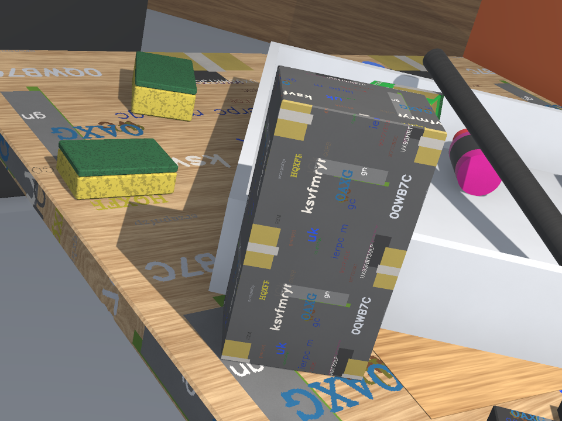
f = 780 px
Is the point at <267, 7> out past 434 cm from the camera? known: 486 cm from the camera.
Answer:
Yep.
